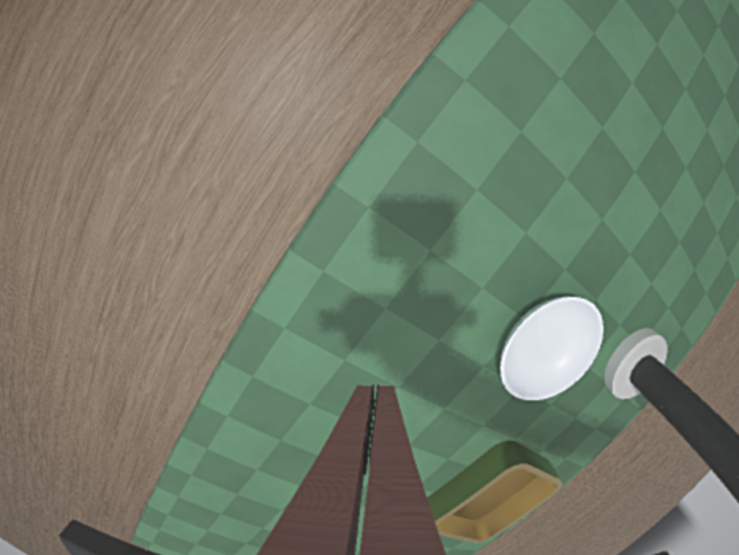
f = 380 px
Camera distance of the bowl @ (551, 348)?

13.3 inches

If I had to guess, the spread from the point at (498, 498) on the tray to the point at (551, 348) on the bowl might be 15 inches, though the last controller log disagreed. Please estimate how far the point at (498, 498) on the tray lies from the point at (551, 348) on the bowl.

9.8 inches

